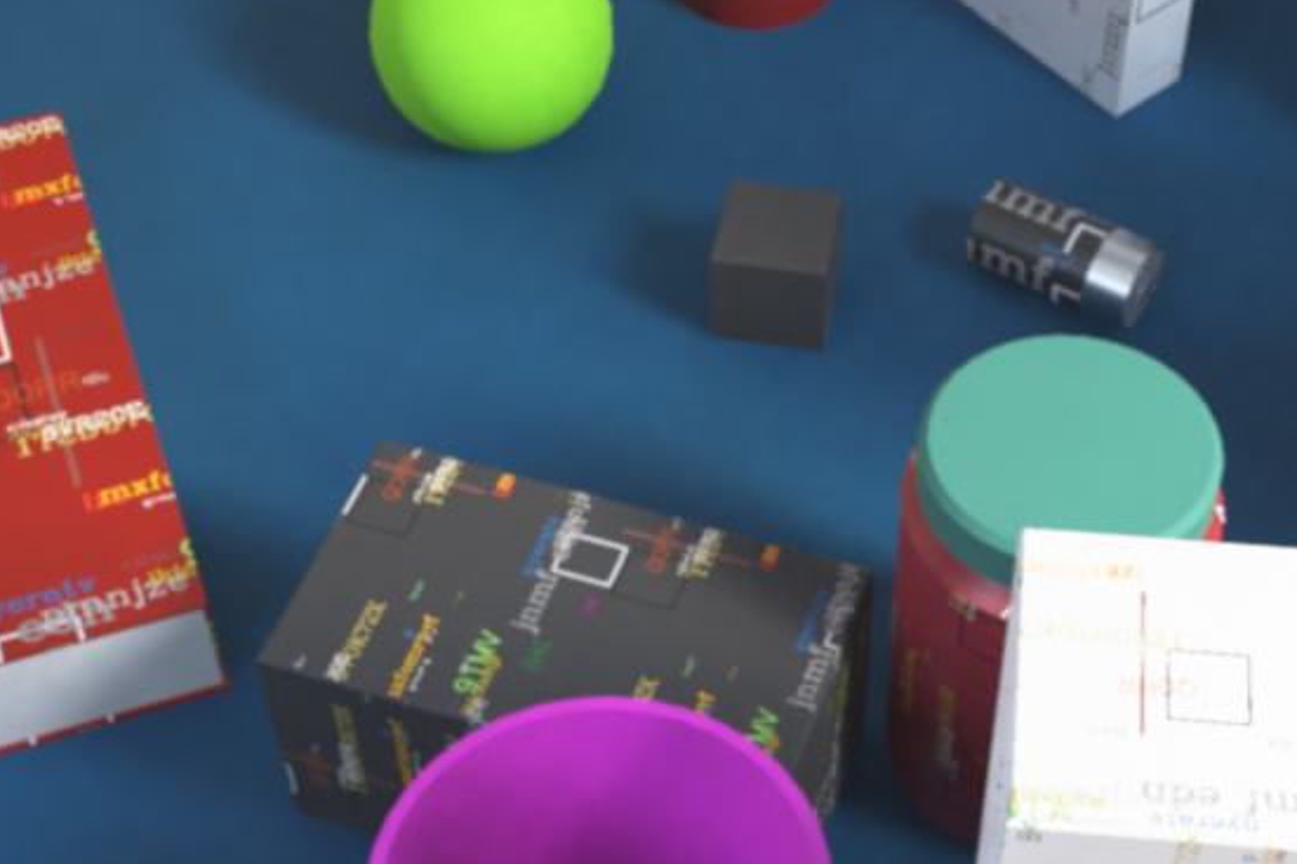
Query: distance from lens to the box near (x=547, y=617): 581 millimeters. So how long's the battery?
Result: 53 millimeters
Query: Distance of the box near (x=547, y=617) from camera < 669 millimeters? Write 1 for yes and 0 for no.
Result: 1
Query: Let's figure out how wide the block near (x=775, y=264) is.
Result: 35 millimeters
